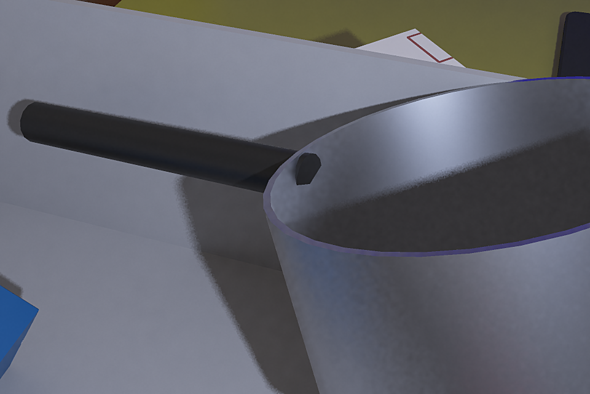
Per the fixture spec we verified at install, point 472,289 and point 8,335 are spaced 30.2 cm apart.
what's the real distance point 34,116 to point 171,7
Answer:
Straight line: 42.7 cm.
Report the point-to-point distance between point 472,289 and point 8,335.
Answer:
30.2 cm, as you mentioned.
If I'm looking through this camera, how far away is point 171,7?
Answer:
93.1 cm.
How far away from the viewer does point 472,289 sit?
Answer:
The depth is 30.9 cm.
